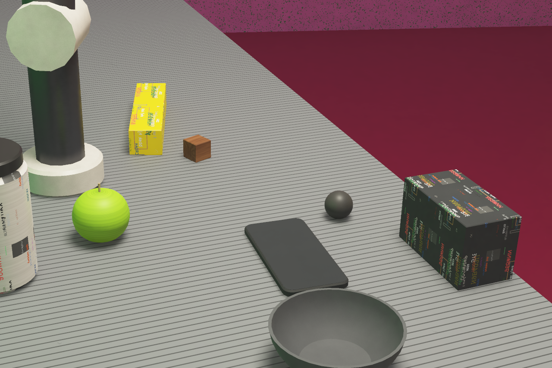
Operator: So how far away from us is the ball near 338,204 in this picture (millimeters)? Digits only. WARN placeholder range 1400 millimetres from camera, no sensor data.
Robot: 1054
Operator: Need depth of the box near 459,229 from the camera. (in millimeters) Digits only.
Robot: 917
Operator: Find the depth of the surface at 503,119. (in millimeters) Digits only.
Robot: 3586
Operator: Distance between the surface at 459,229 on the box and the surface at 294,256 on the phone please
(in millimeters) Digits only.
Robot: 179
